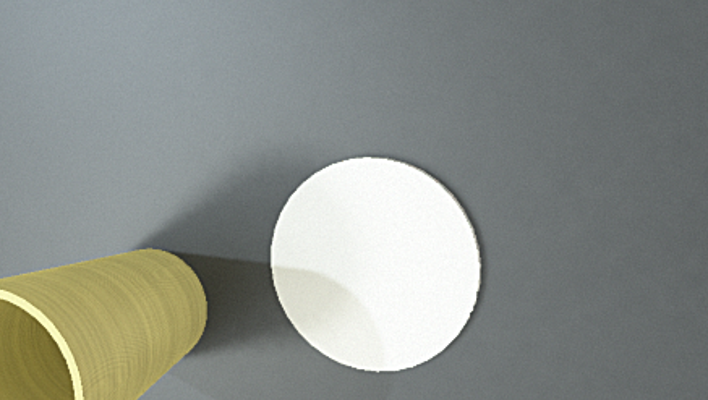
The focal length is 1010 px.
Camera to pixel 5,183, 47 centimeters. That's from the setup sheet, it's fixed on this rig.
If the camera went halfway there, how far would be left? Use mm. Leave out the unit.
235

